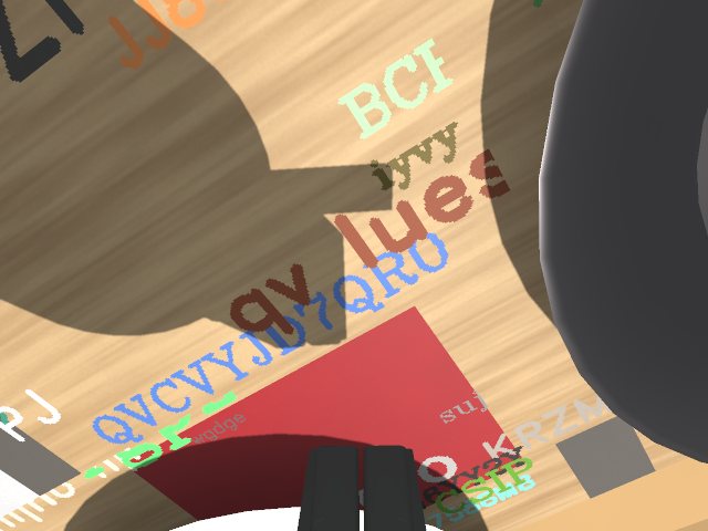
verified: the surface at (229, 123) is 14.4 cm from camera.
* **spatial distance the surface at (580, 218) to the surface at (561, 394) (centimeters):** 8.8
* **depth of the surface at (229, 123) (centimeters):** 14.4
